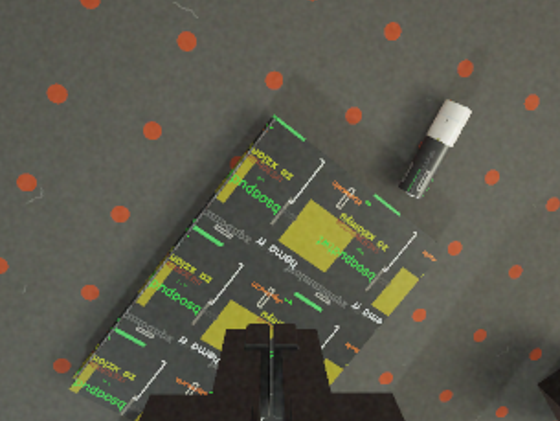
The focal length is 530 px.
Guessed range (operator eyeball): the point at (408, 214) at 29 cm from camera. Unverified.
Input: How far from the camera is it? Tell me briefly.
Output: Roughly 37.1 cm.
